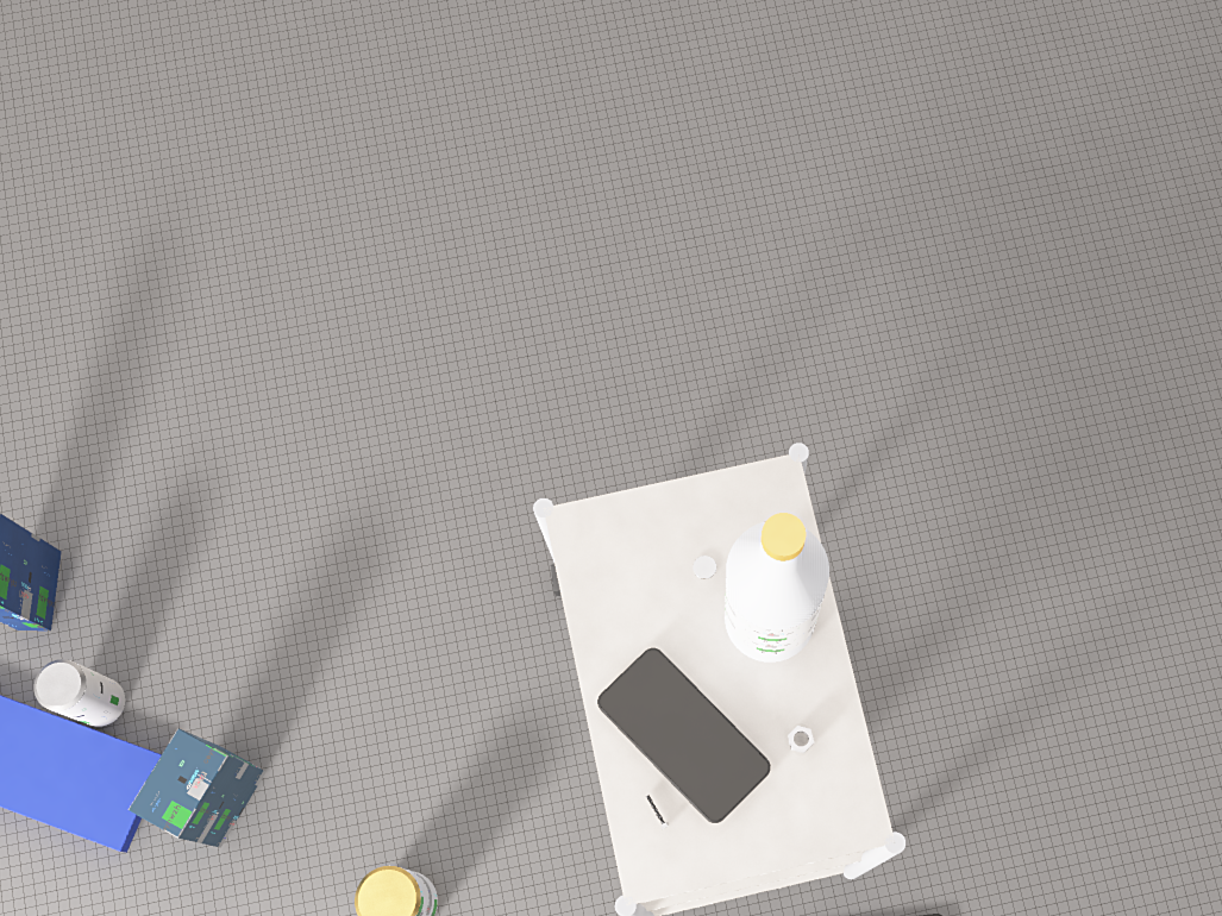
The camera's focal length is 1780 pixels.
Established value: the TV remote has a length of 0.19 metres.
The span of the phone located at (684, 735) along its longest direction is 0.14 metres.
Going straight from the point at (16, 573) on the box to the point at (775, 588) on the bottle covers 0.98 metres.
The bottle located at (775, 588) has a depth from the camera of 1.26 metres.
